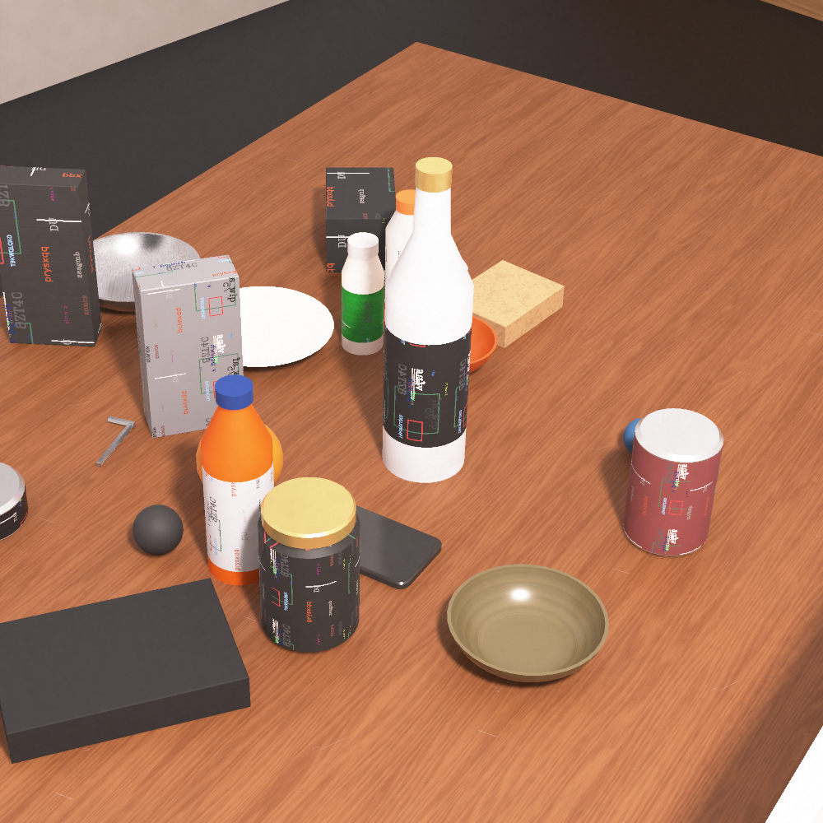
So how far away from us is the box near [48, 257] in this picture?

Around 1.6 meters.

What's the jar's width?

Around 0.08 meters.

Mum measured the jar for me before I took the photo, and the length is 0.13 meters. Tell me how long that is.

0.13 meters.

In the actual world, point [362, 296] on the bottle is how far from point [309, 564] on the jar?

Around 0.41 meters.

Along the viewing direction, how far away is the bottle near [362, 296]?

Around 1.52 meters.

